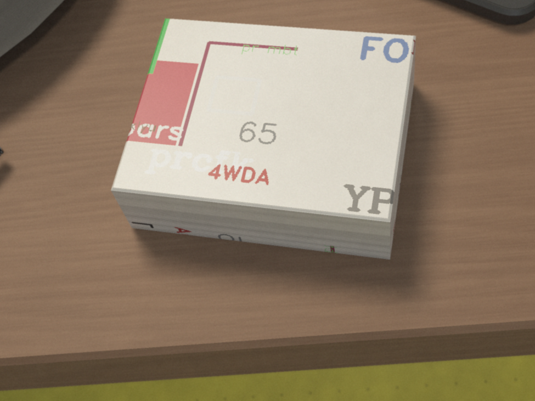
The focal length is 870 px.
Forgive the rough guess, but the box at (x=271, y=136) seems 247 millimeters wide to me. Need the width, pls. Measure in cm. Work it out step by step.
Distance from the camera ≈ 28.5 cm
Opposite edges: (135, 114), (404, 147)
Span in pixels = √((404 − 135)² + (147 − 114)²) = 271 px
True span = distance from the camera × span in pixels / focal length = 28.5 × 271 / 870 = 8.9 cm
